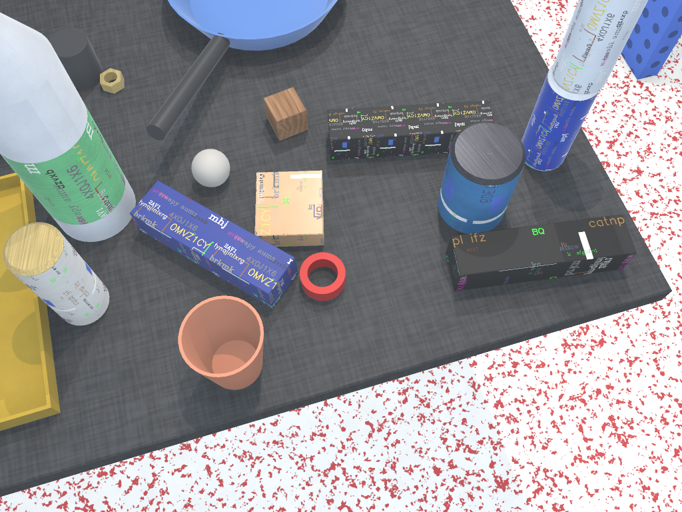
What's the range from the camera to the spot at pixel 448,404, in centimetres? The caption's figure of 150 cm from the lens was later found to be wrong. 140.4 cm
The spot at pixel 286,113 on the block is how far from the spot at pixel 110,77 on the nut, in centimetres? 24.2 cm
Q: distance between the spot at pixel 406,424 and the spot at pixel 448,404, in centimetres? 9.9 cm
